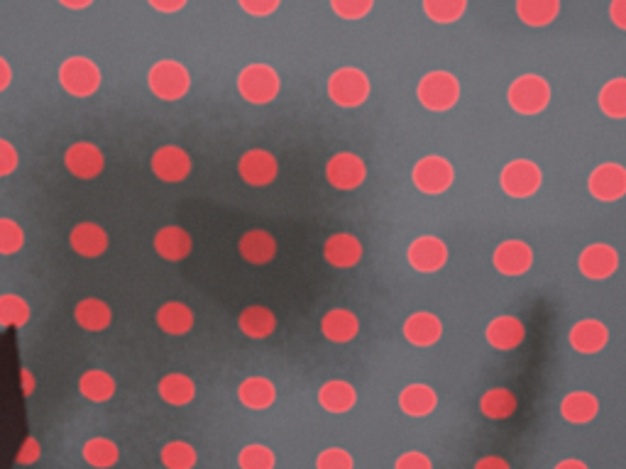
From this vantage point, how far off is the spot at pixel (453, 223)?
About 16.1 centimeters

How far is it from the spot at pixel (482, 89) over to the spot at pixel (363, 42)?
About 2.2 centimeters

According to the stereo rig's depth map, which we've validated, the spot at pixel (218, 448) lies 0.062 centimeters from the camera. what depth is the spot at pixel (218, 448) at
0.062 centimeters can't be right. It looks like about 18.5 centimeters.

